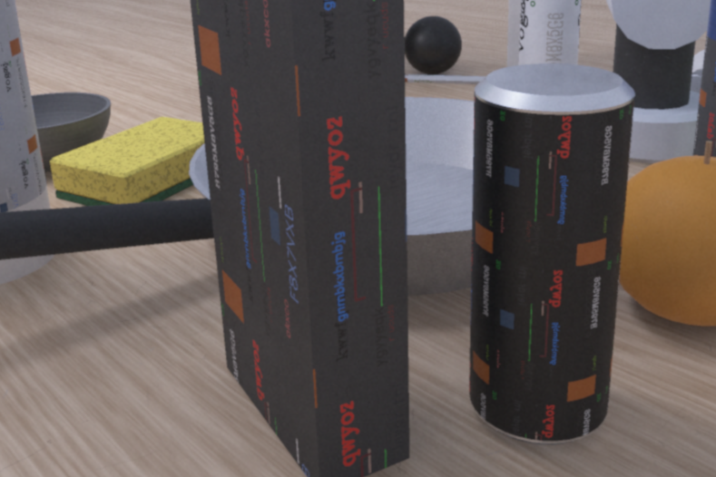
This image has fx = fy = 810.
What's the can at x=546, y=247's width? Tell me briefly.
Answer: Somewhere near 5.1 centimeters.
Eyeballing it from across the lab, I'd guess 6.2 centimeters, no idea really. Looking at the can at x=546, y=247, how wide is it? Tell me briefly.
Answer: I'd estimate 5.1 centimeters.
